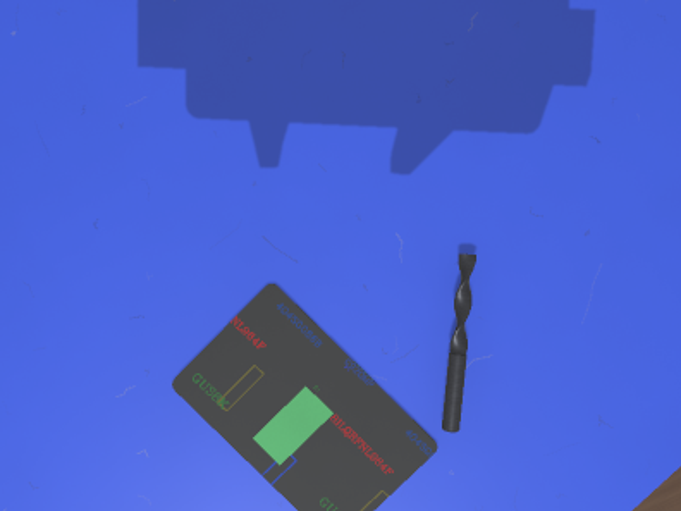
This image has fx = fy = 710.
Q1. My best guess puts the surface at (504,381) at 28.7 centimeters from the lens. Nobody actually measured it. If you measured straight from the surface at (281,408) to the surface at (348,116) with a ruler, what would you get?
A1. Approximately 10.7 centimeters.

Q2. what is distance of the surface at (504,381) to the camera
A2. Approximately 25.5 centimeters.

